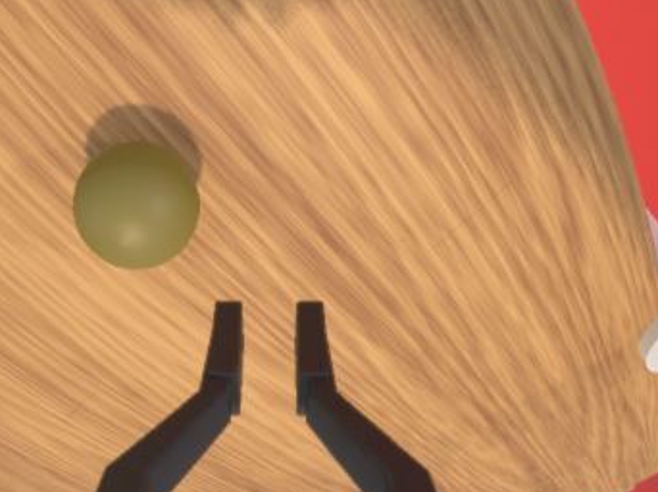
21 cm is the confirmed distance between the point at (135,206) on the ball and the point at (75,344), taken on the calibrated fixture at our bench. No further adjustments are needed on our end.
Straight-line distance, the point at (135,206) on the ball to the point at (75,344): 21 cm.
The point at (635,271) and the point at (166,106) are 36 cm apart.
